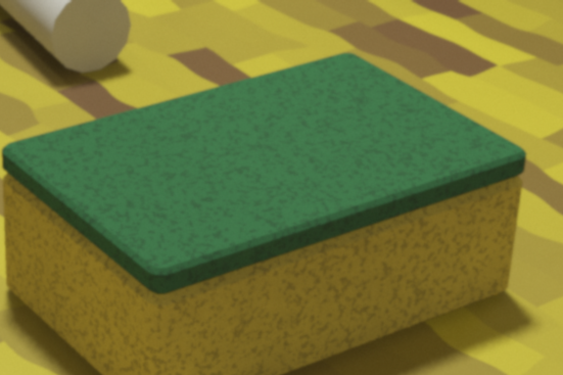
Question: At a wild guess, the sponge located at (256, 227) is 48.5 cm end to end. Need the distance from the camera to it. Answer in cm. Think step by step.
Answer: Actual size ≈ 11.5 cm
Opposite edges: (21, 298), (525, 162)
Size in pixels = √((525 - 21)² + (298 - 162)²) = 522 px
Focal length ≈ 1720 px
Distance = focal length · actual size / size in pixels = 1720 · 11.5 / 522 = 37.9 cm
